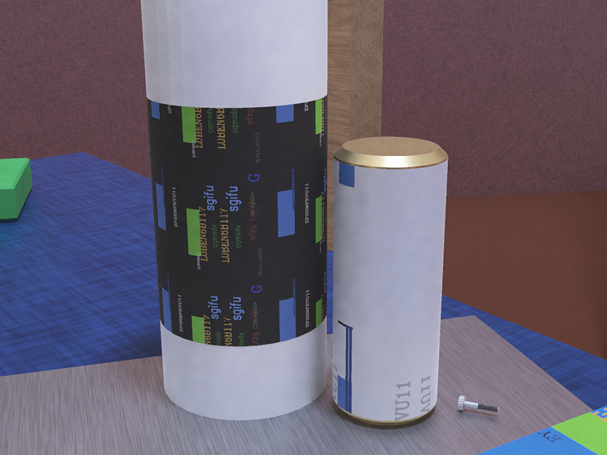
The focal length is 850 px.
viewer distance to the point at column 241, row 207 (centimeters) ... 39
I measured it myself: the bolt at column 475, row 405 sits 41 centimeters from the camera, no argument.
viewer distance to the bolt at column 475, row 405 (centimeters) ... 41
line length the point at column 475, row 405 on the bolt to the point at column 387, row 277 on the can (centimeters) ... 9
